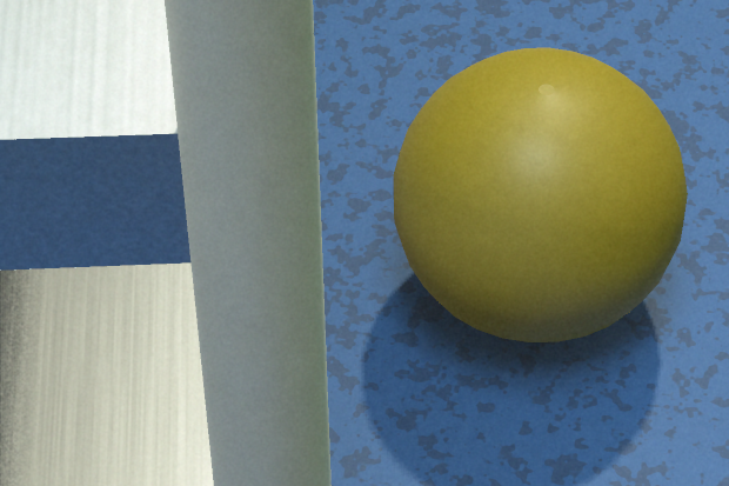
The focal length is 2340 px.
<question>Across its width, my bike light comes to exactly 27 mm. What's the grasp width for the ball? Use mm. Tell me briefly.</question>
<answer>It's about 55 mm across.</answer>
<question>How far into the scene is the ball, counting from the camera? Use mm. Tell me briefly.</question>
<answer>It's about 423 mm away.</answer>
